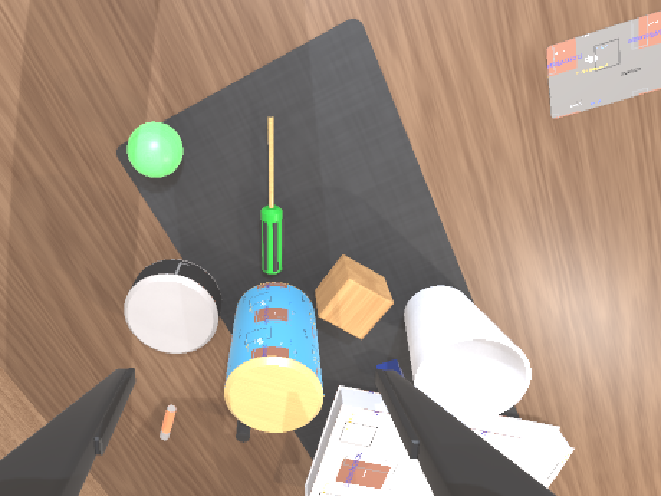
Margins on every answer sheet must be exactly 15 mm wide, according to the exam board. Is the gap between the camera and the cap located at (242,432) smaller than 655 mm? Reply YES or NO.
YES
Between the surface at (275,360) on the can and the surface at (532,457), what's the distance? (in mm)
Approximately 319 mm
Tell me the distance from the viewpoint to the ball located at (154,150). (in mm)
Approximately 324 mm
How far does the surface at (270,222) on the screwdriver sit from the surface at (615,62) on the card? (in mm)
Approximately 271 mm
